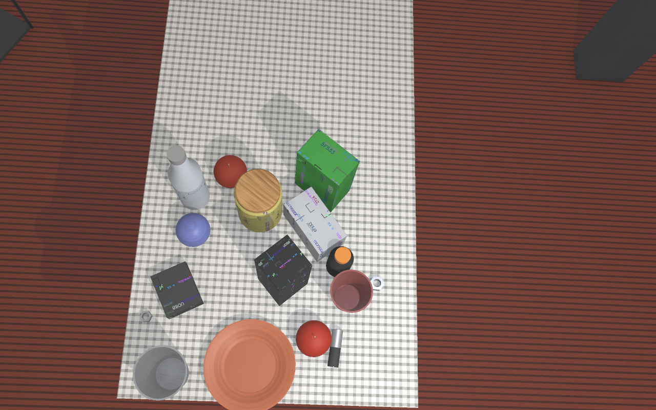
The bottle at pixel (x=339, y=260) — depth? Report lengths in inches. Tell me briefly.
The bottle at pixel (x=339, y=260) is at a depth of 42.5 inches.
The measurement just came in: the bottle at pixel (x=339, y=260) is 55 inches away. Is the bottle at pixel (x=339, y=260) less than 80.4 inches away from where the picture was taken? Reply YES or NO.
YES
